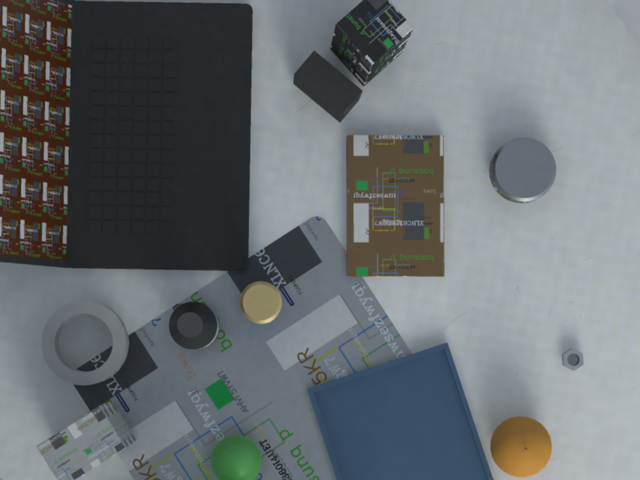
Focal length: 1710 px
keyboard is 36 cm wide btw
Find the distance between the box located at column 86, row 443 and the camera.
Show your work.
Physical span ≈ 6.1 cm
Edges: (73, 422), (100, 464)
Apparent span = √((100 - 73)² + (464 - 422)²) = 50 px
Depth = focal length · physical span / apparent span = 1710 · 6.1 / 50 = 208.6 cm
